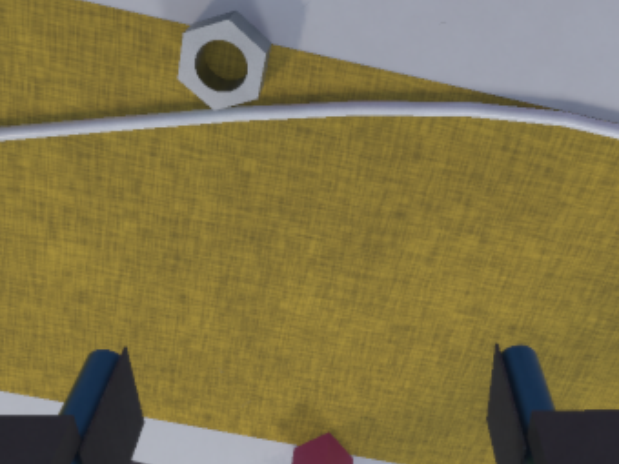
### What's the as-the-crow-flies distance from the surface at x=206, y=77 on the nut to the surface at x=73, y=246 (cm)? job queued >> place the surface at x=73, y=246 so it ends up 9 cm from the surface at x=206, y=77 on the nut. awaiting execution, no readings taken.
11.5 cm.

